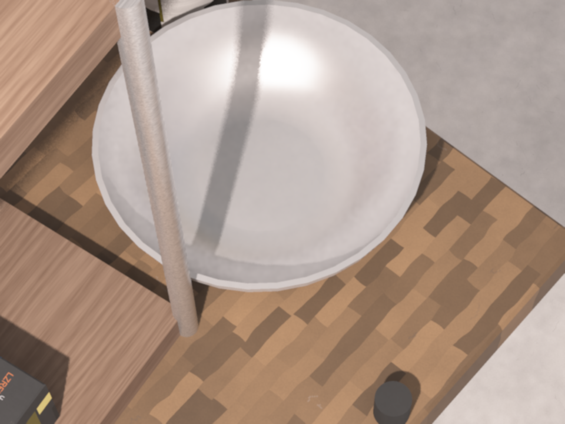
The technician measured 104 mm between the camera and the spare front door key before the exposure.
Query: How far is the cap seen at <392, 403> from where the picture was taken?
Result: 668 mm.
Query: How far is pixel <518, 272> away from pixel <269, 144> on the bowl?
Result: 141 mm.
